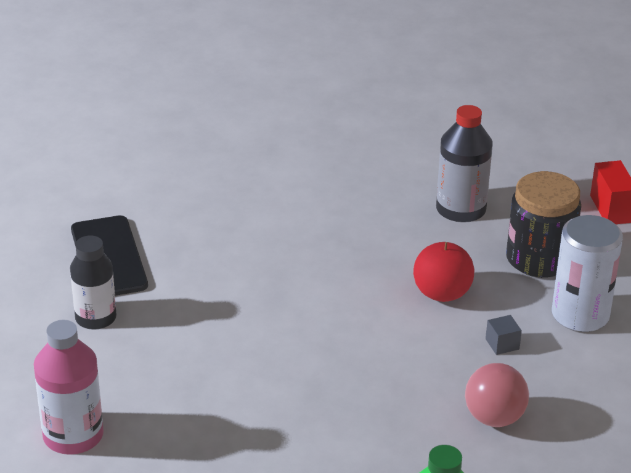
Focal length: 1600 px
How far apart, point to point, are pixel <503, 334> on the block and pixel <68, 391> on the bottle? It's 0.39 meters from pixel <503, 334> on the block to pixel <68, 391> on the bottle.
0.39 meters
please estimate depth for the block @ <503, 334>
1.42 meters
